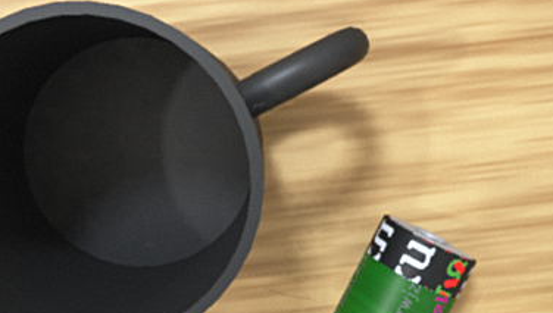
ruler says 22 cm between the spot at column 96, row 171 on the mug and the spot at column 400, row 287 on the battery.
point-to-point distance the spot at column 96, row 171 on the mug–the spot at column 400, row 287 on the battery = 22 cm.
